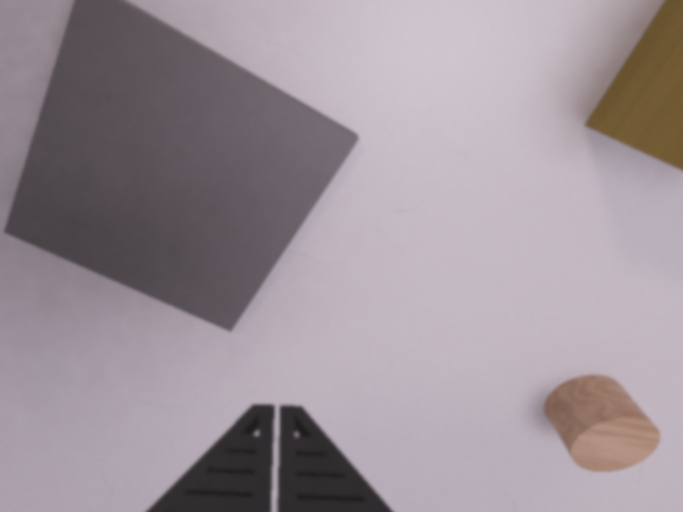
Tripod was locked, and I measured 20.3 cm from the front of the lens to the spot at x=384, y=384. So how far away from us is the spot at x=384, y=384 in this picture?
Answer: 20.3 cm.
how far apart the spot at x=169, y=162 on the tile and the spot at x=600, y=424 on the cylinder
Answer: 18.6 cm.
